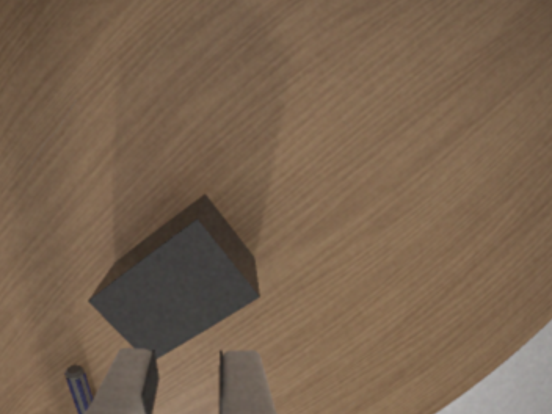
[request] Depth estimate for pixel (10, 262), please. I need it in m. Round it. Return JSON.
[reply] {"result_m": 0.24}
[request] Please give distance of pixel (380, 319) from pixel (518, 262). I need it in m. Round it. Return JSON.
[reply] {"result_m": 0.15}
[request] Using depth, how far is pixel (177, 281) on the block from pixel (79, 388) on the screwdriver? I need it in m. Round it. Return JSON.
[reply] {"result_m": 0.18}
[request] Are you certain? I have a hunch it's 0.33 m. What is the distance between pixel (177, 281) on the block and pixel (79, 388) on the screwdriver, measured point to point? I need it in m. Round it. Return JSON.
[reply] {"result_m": 0.18}
